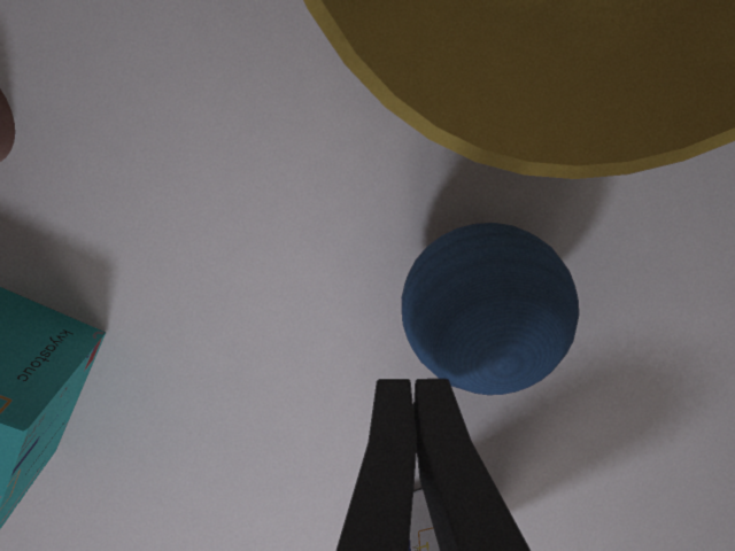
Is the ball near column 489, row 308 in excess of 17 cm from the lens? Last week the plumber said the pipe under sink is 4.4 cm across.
no
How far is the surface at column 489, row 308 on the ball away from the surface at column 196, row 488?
18.8 cm
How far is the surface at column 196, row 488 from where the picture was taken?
22.2 cm
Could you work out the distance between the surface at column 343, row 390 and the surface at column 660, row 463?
15.2 cm
